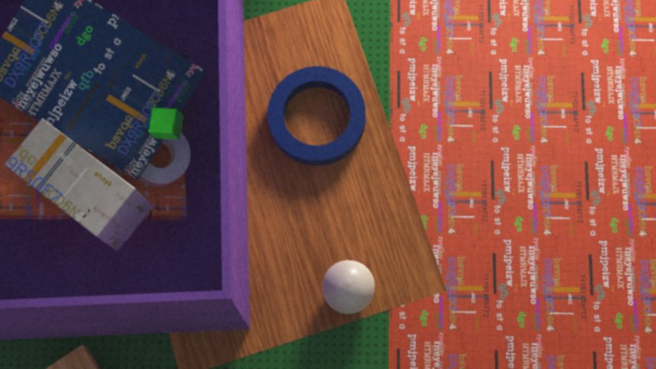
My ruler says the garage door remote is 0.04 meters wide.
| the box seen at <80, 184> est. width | 0.06 meters |
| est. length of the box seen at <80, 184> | 0.14 meters |
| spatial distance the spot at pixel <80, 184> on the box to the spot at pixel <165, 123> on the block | 0.11 meters |
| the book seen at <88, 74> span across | 0.17 meters |
